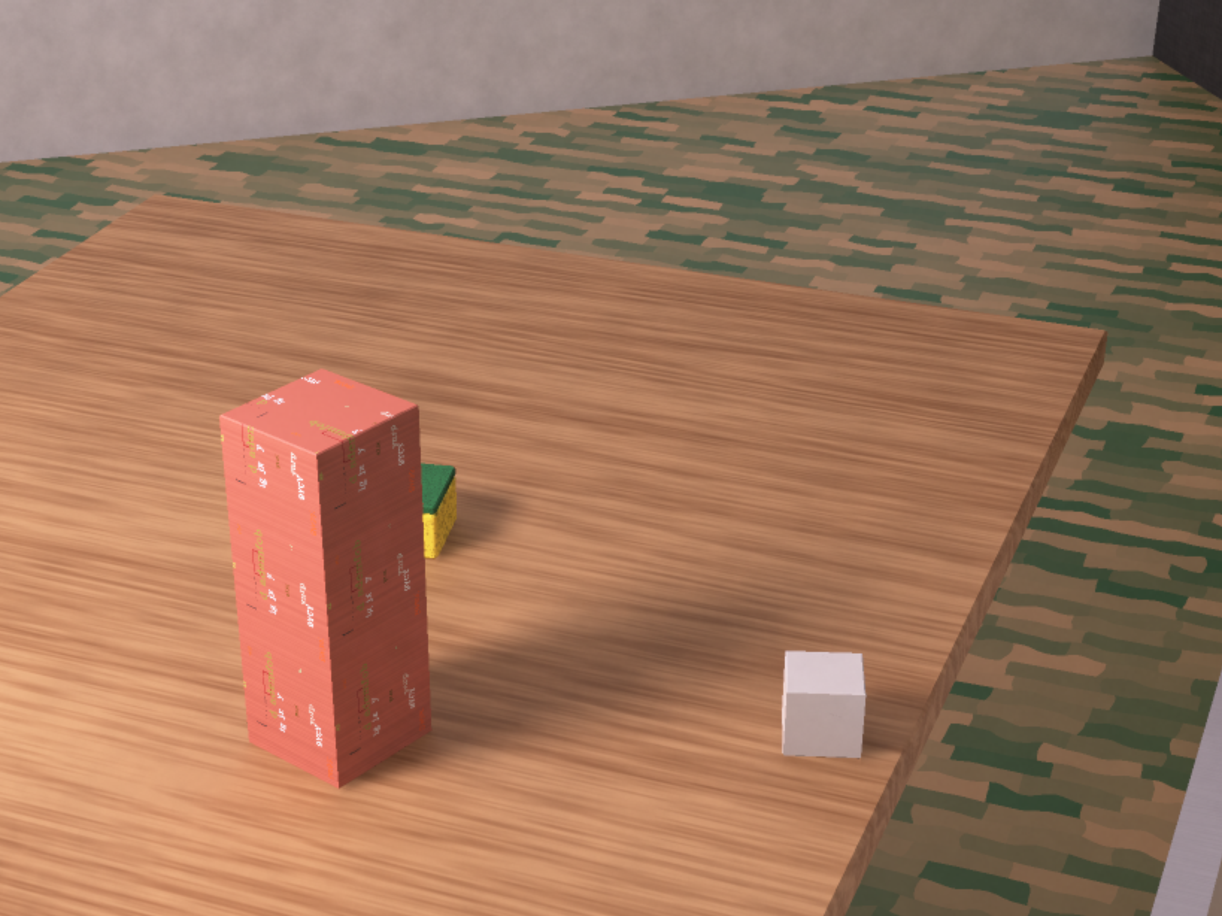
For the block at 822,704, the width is 0.04 metres.
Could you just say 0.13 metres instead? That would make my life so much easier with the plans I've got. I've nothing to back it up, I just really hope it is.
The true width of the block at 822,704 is 0.04 metres.
